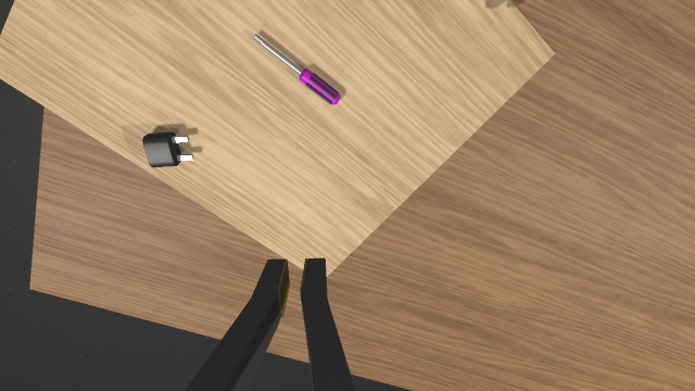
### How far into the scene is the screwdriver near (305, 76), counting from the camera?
38.4cm

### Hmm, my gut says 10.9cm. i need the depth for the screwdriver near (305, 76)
38.4cm

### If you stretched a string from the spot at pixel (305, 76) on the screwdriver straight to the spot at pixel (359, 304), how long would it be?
34.2cm

